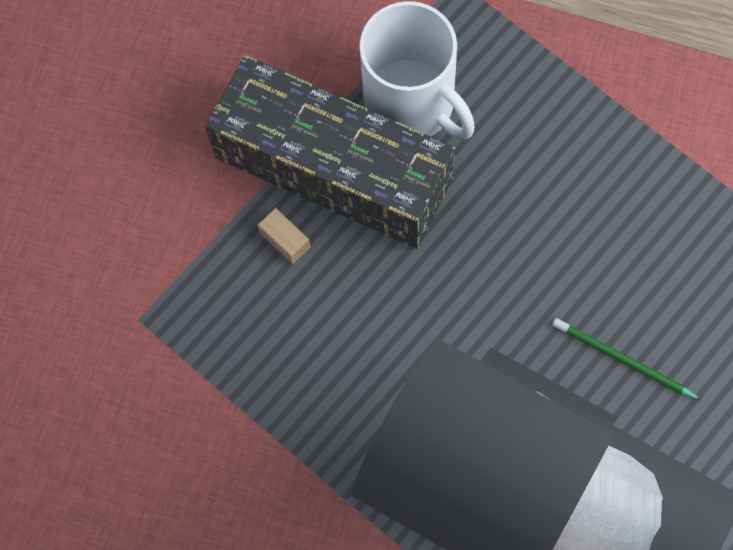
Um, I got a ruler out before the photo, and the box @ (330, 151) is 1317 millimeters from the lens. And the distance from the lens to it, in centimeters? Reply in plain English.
The answer is 131.7 cm.
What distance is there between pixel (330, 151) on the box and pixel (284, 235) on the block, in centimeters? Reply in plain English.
I get 8.5 cm.
